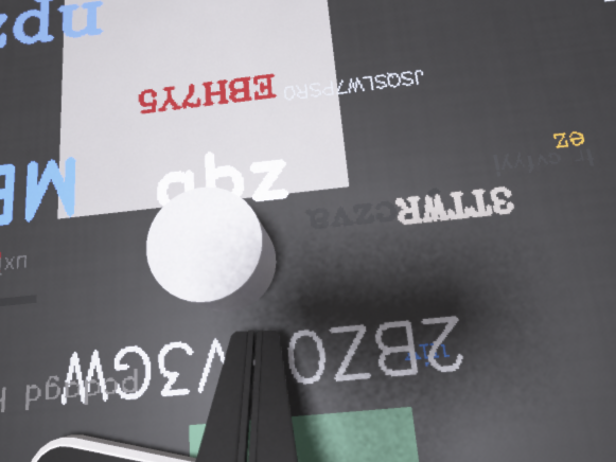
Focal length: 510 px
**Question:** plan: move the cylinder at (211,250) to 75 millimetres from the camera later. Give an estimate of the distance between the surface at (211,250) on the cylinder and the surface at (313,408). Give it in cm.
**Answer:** 5.3 centimetres

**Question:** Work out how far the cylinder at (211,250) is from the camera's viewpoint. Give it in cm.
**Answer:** 12.7 centimetres

